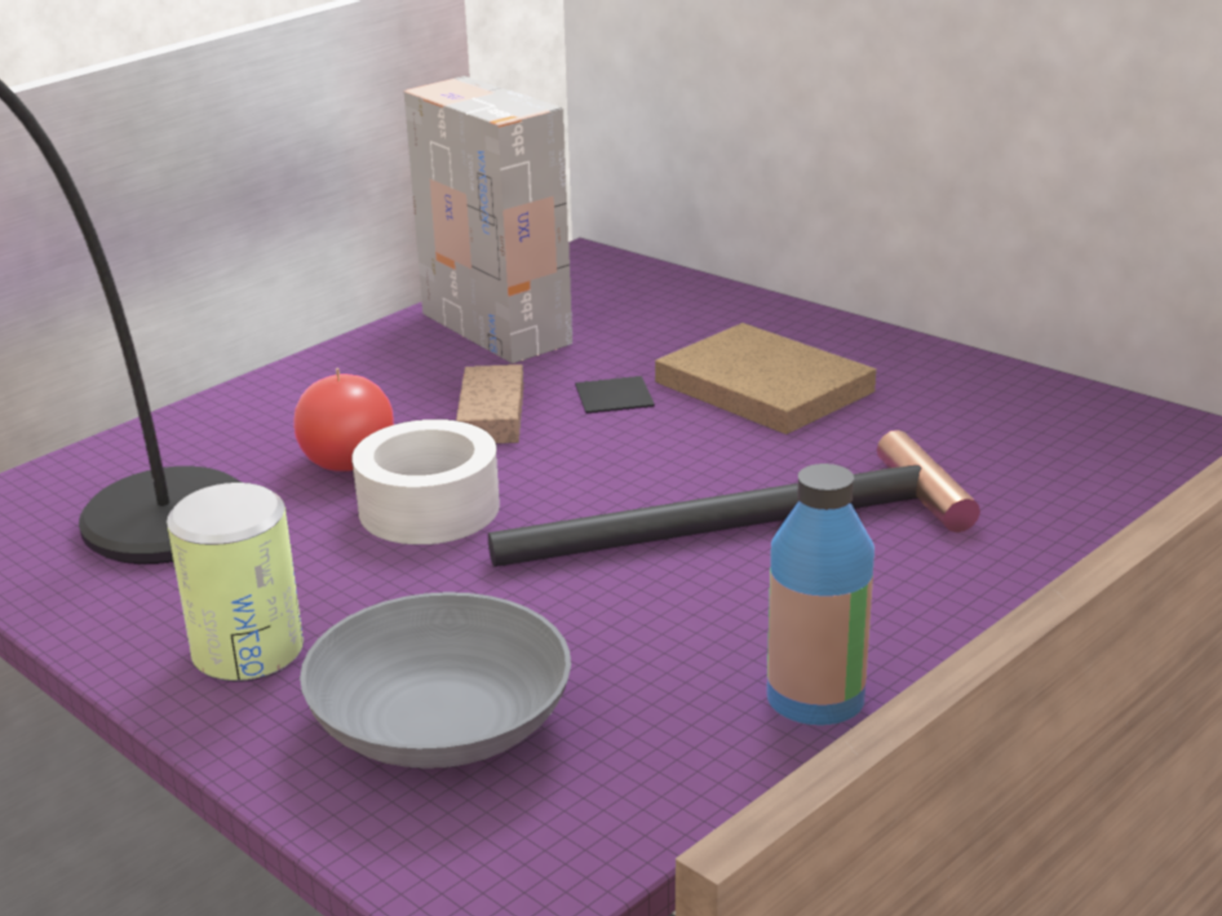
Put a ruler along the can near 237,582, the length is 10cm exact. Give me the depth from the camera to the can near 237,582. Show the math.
True size ~ 10.0 cm (as stated)
Edges: (221, 484), (249, 680)
Apparent size = sqrt((249 - 221)**2 + (680 - 484)**2) = 198 px
Focal length ~ 1610 px
Depth = focal length * true size / apparent size = 1610 * 10.0 / 198 = 81.3 cm
